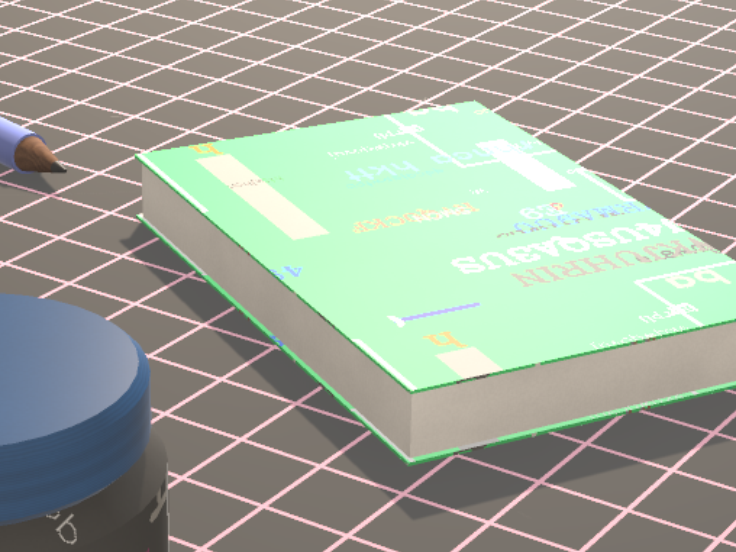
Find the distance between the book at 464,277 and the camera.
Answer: Around 0.648 m.
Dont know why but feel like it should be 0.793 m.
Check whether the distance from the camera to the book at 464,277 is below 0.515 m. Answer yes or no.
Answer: No.
